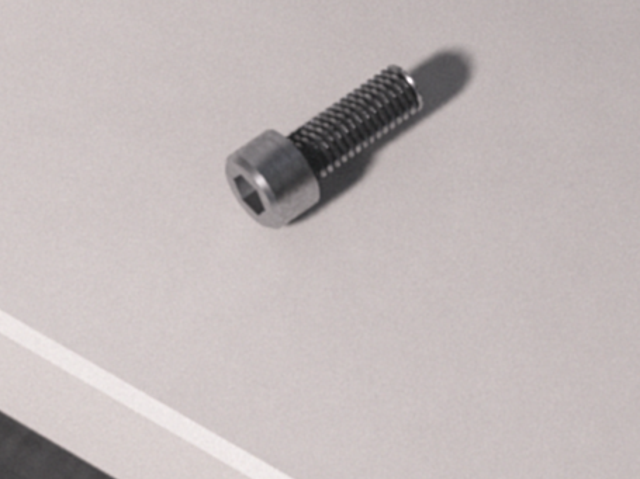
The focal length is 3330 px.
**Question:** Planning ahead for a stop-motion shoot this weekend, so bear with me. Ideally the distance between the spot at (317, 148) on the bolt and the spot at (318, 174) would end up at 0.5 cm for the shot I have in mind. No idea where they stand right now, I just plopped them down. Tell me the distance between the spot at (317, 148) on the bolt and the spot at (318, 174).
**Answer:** The segment joining the spot at (317, 148) on the bolt and the spot at (318, 174) has a length of 0.4 cm.

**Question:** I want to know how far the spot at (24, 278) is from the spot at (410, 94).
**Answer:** A string stretched from the spot at (24, 278) to the spot at (410, 94) would measure 6 cm.

